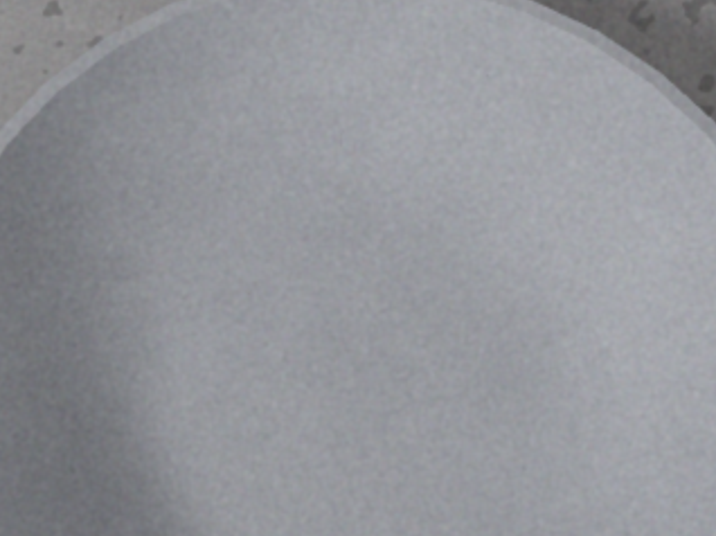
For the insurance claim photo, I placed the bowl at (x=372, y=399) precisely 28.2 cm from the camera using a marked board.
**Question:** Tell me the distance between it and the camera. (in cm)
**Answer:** 28.2 cm.

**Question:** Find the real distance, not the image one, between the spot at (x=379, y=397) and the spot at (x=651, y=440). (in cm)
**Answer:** 6.3 cm.

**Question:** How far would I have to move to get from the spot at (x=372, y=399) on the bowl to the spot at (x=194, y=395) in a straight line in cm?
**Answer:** 4.3 cm.

